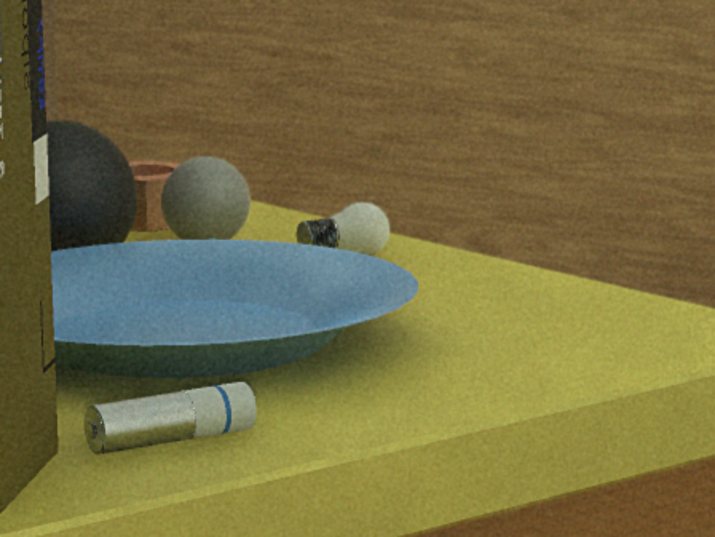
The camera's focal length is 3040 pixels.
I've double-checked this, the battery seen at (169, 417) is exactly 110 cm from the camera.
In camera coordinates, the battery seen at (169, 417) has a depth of 110 cm.
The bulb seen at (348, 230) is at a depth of 140 cm.
